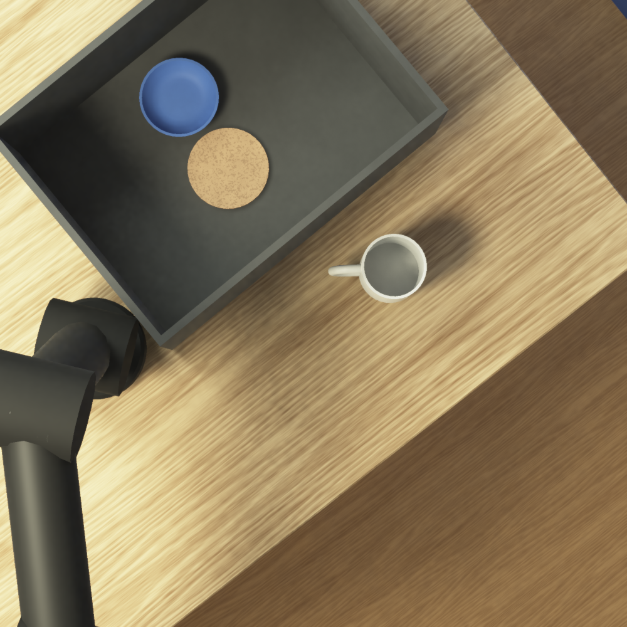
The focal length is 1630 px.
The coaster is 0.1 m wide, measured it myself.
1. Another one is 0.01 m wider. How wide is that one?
0.11 m
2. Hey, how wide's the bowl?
About 0.1 m
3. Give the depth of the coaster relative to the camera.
About 2.02 m
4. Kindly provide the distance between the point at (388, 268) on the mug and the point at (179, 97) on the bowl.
About 0.34 m
